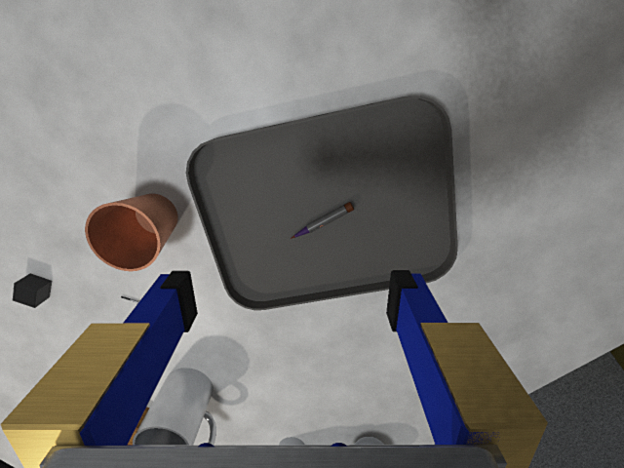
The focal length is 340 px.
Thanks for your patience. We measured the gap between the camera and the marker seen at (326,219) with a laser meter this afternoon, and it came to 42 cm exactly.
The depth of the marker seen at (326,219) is 42 cm.
